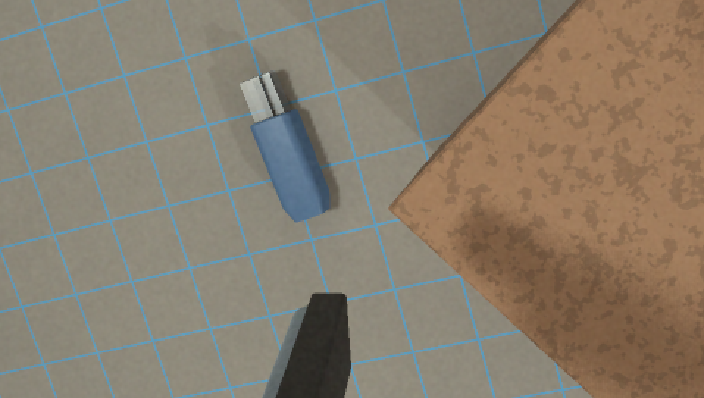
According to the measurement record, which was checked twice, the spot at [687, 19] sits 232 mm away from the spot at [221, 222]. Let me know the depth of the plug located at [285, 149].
~315 mm
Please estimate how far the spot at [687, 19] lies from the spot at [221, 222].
232 mm
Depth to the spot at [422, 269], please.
~329 mm
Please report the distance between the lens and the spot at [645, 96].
~195 mm
